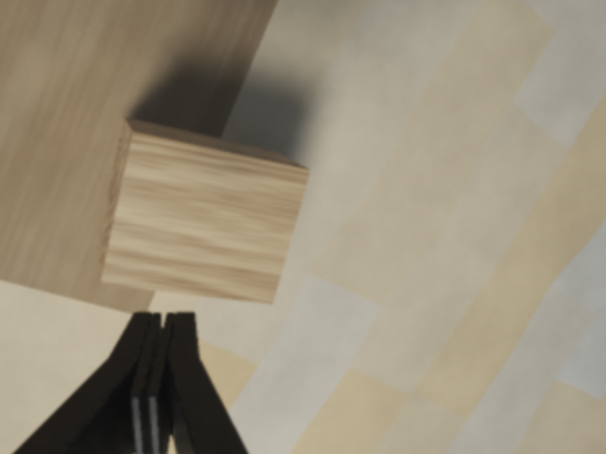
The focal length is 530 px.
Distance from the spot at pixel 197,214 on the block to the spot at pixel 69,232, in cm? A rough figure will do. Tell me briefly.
Looks like 6 cm.
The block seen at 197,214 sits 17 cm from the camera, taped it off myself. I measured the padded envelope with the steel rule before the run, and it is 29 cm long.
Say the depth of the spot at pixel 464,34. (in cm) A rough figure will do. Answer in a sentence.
It's 23 cm away.
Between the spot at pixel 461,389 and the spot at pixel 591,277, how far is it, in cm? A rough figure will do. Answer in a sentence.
It comes to 9 cm.
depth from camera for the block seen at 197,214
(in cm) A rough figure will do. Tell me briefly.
17 cm.
